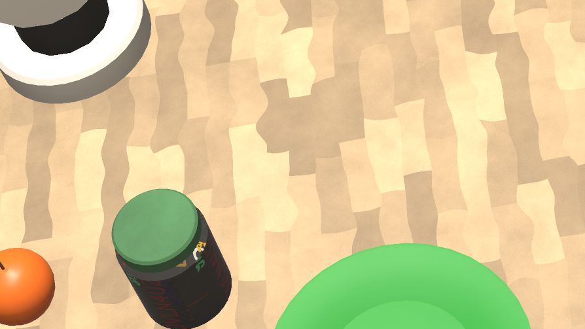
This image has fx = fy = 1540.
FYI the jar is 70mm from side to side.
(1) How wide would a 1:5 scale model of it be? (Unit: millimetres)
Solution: 14
